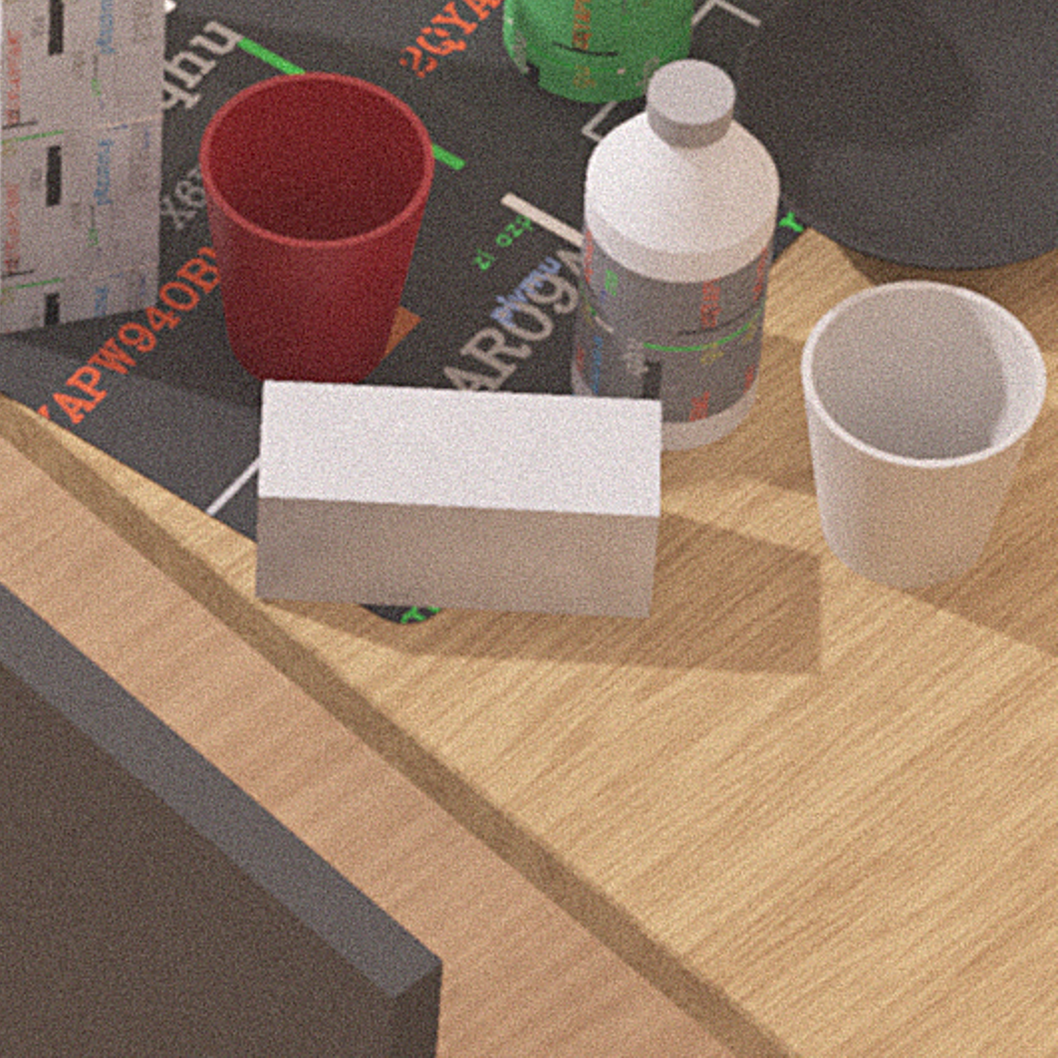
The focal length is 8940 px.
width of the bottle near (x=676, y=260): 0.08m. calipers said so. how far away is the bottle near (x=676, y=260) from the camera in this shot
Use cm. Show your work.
Real size ≈ 8.0 cm, as given
Opposite edges: (583, 245), (769, 264)
Apparent size = √((769 − 583)² + (264 − 245)²) = 187 px
Depth = focal length × real size ÷ apparent size = 8940 × 8.0 ÷ 187 = 382.5 cm
